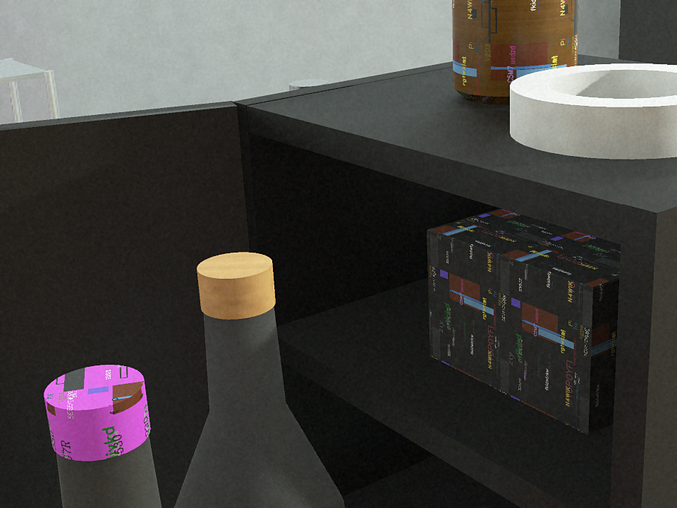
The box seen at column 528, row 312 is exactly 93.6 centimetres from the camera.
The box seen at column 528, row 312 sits 93.6 centimetres from the camera.
